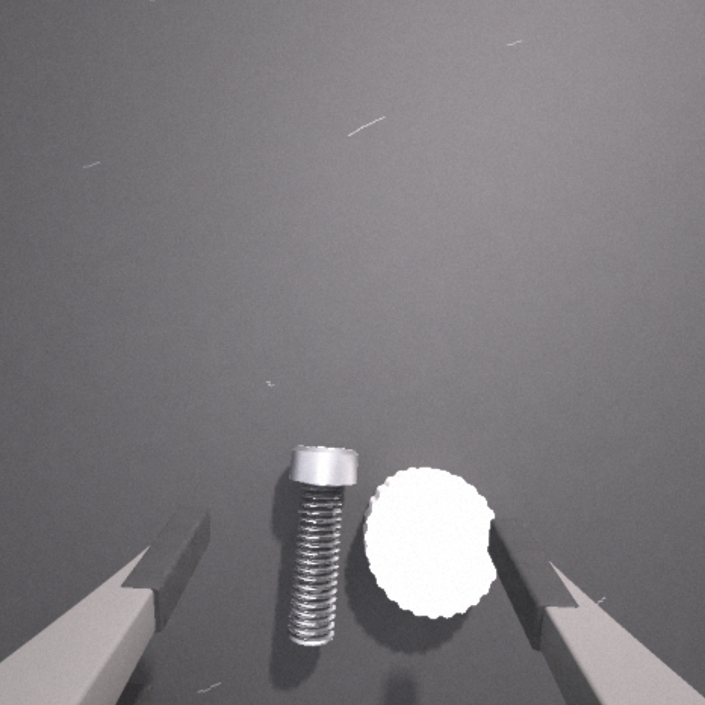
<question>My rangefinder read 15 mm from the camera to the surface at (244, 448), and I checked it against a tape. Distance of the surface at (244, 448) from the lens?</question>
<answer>Roughly 206 mm. The 15 mm figure must have the wrong number or unit.</answer>
